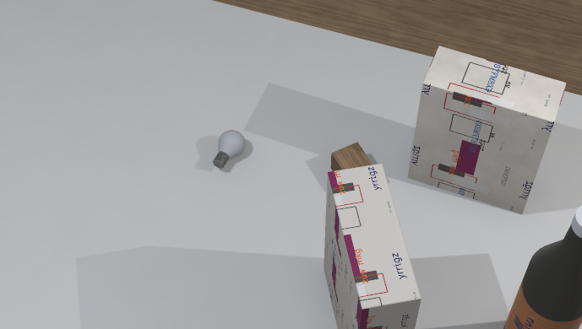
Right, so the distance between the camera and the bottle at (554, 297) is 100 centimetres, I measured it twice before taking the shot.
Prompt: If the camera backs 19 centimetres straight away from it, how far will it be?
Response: 119 centimetres

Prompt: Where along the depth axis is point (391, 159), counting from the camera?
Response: 133.1 centimetres

